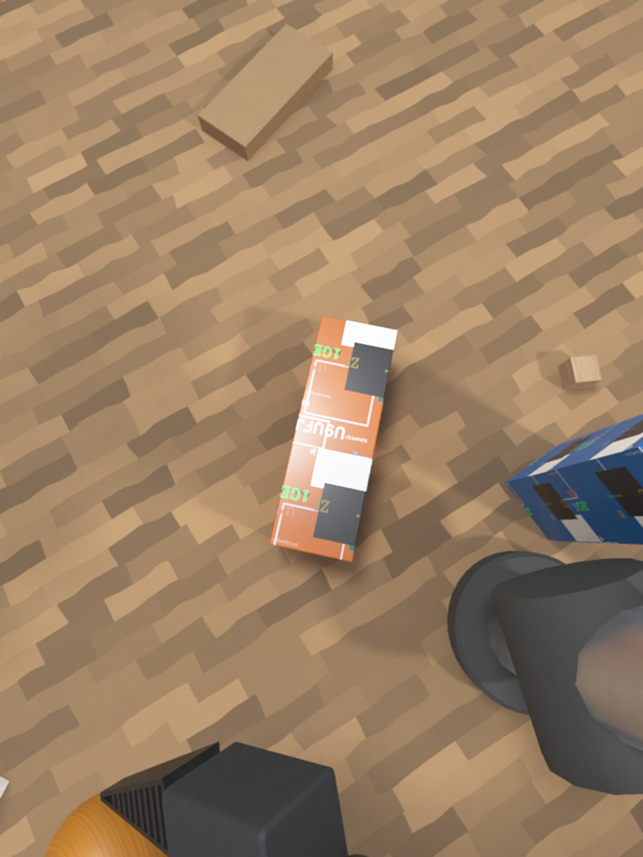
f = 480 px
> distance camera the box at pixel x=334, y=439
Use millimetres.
Approximately 413 mm
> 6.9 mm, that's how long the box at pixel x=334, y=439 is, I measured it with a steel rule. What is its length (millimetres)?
6.9 mm can't be right. It looks like about 206 mm.
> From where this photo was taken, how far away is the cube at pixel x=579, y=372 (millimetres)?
Approximately 481 mm
